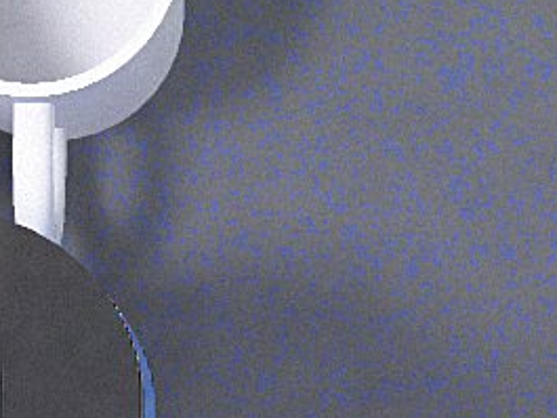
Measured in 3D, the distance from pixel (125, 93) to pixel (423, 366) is 11.4 cm.
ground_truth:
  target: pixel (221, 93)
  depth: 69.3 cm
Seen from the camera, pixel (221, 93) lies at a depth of 69.3 cm.
